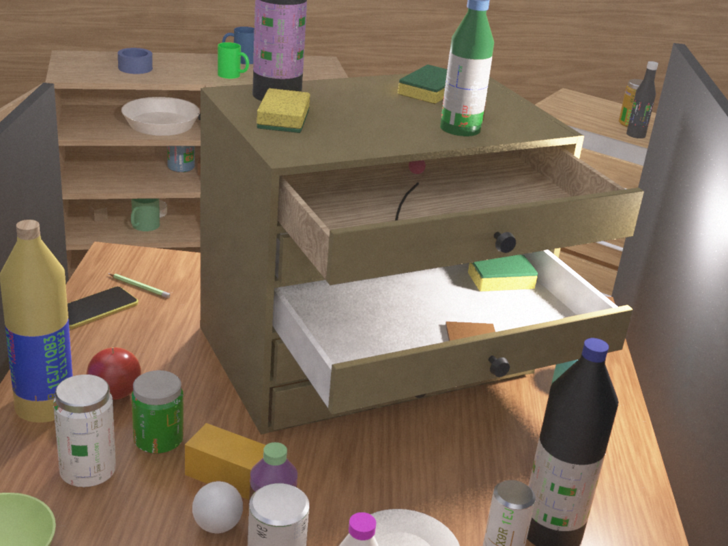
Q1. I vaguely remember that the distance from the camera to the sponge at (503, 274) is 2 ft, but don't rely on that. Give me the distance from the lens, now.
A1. That's 5.1 ft.

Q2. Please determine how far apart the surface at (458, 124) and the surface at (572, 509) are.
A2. 1.8 ft

